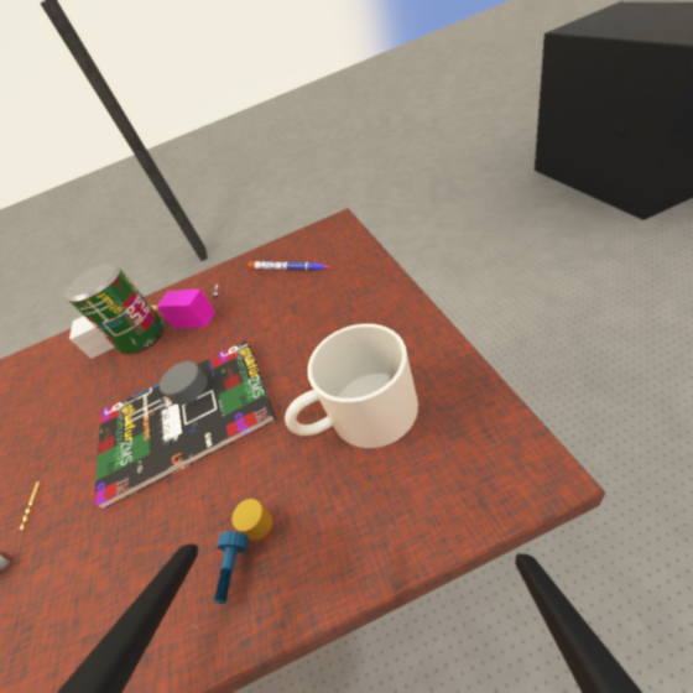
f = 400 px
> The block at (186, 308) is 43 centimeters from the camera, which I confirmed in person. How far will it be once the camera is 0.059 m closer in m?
0.371
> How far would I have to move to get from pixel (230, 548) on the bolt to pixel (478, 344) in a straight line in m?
0.848
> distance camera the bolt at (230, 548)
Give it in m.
0.255
